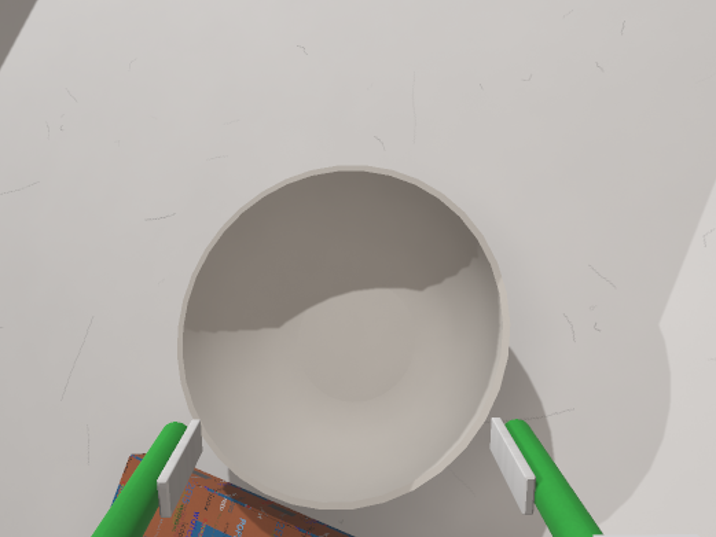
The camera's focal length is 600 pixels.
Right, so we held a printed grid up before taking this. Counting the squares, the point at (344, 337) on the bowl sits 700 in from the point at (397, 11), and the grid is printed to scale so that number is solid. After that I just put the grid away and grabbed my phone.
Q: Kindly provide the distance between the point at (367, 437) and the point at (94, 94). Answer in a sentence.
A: I'd say 11.8 in.
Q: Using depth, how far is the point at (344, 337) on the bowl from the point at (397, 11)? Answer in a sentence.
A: About 7.8 in, going by the photo. Is 700 in a typo?
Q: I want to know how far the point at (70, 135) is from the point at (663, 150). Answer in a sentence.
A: The distance is about 14.3 in.
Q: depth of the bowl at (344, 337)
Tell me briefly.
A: Roughly 12.3 in from the viewpoint.
